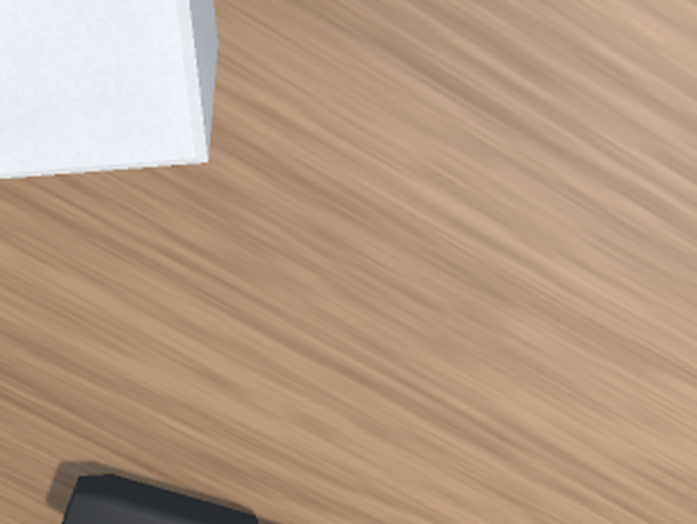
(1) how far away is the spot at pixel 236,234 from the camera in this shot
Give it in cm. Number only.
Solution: 23.2
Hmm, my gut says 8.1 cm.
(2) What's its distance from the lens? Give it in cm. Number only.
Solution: 23.2
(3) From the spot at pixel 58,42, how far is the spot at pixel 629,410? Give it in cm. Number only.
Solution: 13.9
